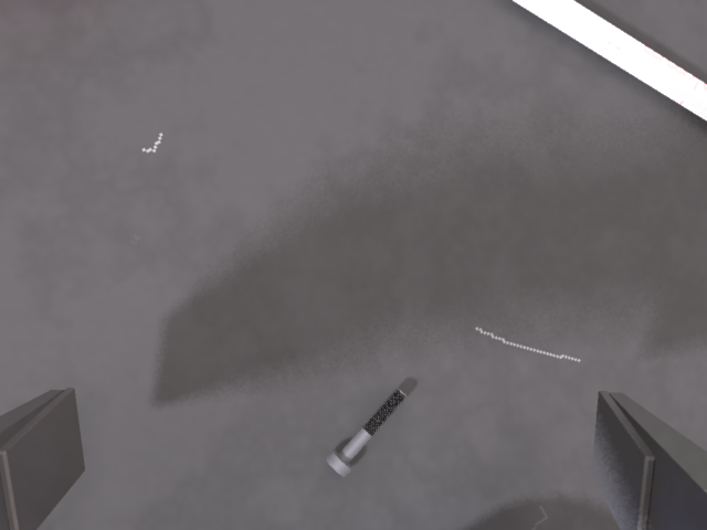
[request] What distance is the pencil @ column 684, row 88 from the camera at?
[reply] 14.6 centimeters
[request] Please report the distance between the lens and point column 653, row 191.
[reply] 15.2 centimeters
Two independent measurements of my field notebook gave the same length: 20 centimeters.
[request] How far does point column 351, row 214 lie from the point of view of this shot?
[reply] 14.4 centimeters
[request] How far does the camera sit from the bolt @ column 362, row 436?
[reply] 14 centimeters
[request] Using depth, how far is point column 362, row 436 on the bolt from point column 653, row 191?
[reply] 8.8 centimeters
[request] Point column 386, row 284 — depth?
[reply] 14.5 centimeters
